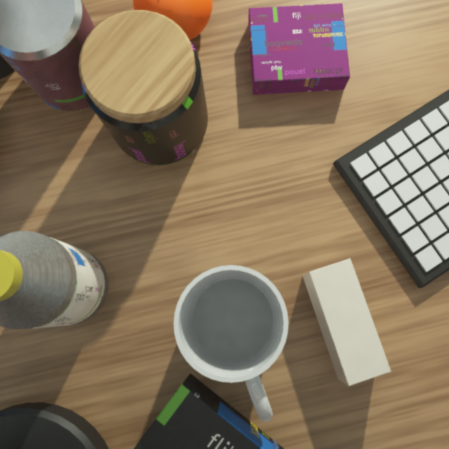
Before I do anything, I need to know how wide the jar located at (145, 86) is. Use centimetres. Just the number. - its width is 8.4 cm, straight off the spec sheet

8.4

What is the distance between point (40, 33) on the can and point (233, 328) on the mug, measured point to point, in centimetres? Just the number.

27.4

